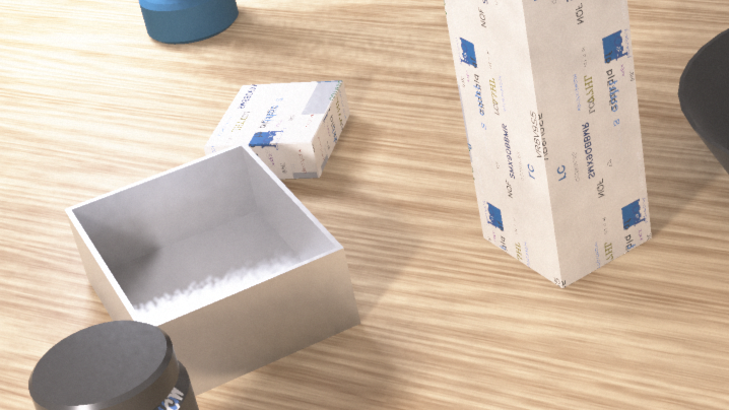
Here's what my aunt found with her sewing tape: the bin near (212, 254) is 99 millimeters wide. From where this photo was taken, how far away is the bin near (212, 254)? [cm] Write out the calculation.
Real size ≈ 9.9 cm (given)
Endpoints: (109, 312), (317, 220)
Size in the image = √((317 − 109)² + (312 − 220)²) = 227 px
Focal length ≈ 1470 px
Distance = focal length × real size ÷ size in the image = 1470 × 9.9 ÷ 227 = 64.1 cm
